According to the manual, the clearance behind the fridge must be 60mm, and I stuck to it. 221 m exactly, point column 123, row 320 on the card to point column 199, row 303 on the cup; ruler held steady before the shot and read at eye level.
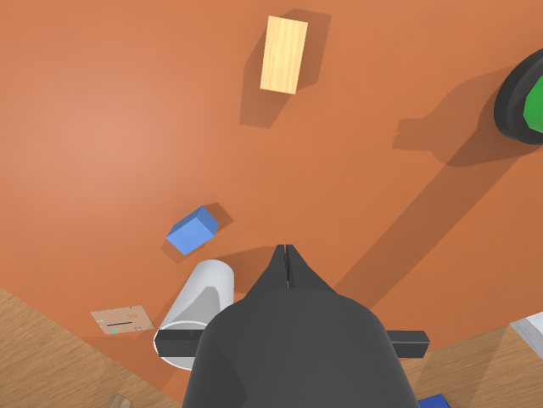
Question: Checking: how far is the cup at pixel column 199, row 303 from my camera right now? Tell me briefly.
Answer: Close to 280mm.

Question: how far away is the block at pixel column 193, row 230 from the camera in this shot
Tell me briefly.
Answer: I'd estimate 303mm.

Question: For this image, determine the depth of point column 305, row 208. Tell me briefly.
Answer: 321mm, roughly.

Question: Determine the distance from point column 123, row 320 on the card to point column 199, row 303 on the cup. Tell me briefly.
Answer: Roughly 221mm. The 221 m figure must have the wrong number or unit.

